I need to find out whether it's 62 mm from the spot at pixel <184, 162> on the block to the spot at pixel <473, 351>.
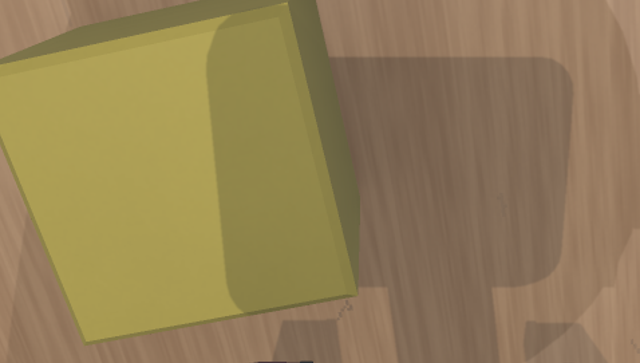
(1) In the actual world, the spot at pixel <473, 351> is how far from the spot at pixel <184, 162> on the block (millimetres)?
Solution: 71 mm.
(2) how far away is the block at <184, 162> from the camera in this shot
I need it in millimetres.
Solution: 83 mm.
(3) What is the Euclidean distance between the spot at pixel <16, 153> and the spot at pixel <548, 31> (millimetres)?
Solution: 75 mm.
